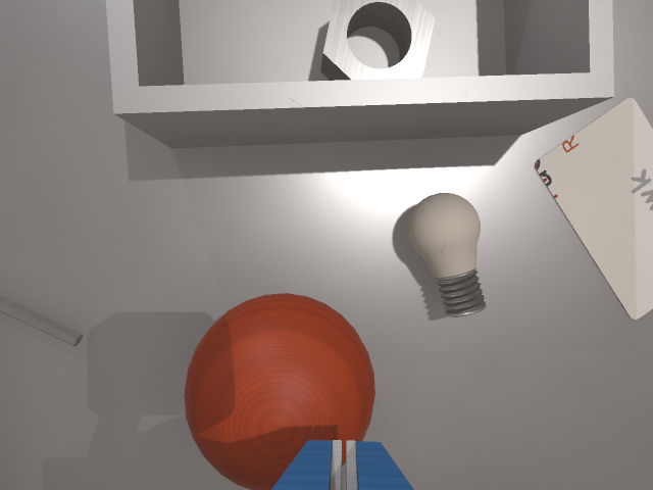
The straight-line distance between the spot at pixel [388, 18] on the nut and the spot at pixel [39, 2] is 14 cm.
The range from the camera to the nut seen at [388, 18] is 17 cm.
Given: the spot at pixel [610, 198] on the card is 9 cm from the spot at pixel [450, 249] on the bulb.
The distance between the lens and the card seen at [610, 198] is 20 cm.
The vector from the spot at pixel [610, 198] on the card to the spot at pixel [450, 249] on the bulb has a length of 9 cm.
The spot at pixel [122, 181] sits 19 cm from the camera.
